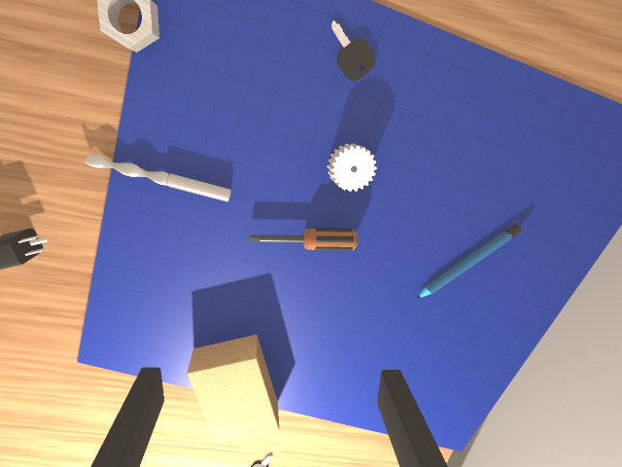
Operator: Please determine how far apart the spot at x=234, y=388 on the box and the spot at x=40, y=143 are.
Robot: Approximately 0.296 m.
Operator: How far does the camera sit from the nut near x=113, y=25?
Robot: It's about 0.246 m away.
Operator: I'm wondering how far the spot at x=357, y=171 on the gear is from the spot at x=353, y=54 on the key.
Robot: I get 0.095 m.
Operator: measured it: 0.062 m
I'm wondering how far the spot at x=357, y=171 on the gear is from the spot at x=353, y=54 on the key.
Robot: It comes to 0.062 m.
